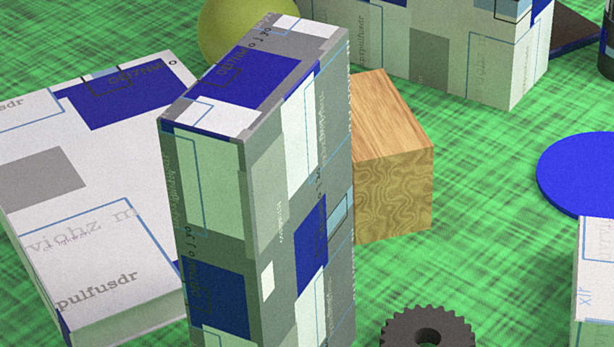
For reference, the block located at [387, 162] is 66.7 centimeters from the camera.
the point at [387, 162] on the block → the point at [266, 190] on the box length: 20.6 centimeters
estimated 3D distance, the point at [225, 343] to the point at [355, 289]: 15.7 centimeters
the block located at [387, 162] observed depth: 66.7 centimeters
